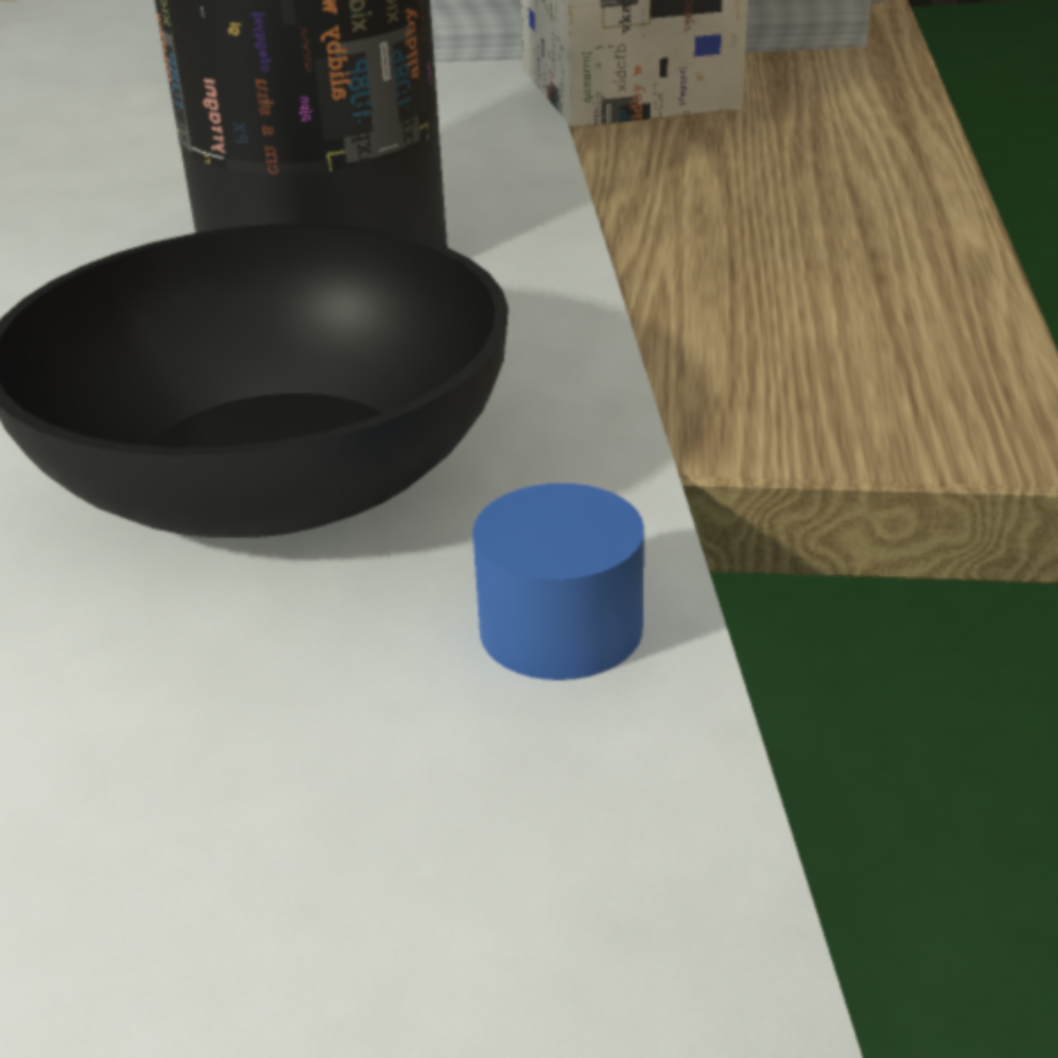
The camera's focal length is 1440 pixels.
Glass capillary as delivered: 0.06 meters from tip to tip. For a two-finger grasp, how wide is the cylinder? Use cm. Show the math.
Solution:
Distance ≈ 27.3 cm
Endpoints: (476, 581), (642, 581)
Size in pixels = 642 - 476 = 166 px
Real size = distance × size in pixels / focal length = 27.3 × 166 / 1440 = 3.1 cm
